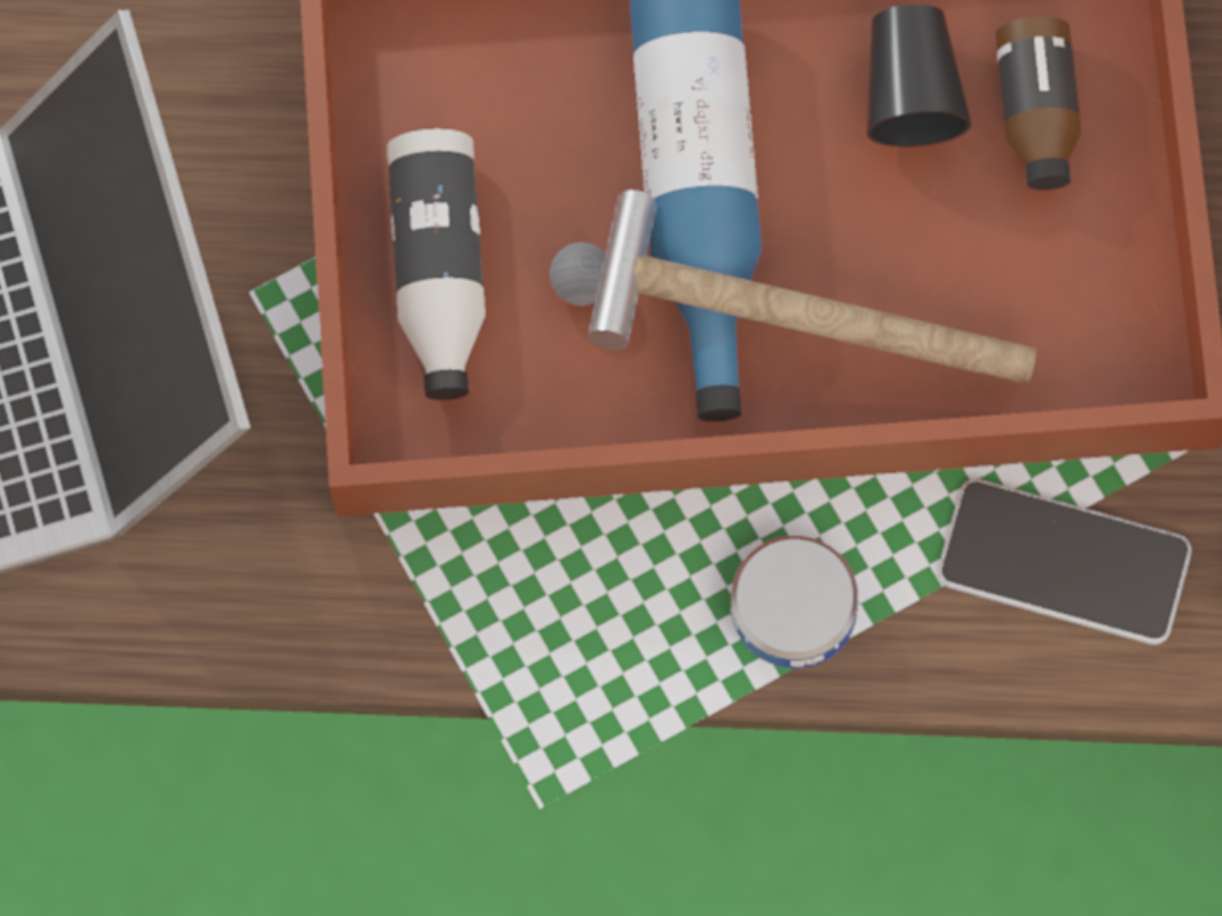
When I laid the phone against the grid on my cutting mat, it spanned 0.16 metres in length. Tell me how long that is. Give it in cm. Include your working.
Actual size = 16.0 cm (from the question)
There's nothing to calculate: the length is 16.0 cm.
